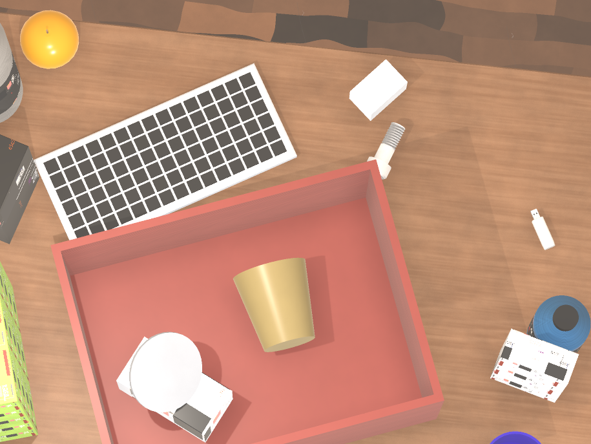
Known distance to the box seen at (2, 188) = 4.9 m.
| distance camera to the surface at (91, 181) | 5.13 m |
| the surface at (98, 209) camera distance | 5.12 m |
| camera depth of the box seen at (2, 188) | 4.9 m |
